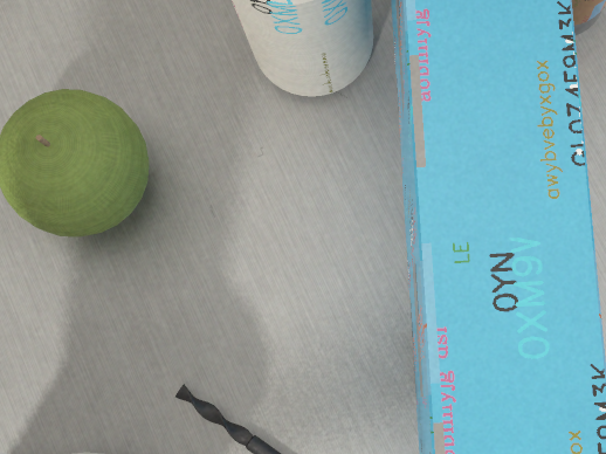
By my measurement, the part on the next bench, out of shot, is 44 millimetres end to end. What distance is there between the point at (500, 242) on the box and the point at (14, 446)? About 293 millimetres.
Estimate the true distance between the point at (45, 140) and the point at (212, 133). About 95 millimetres.
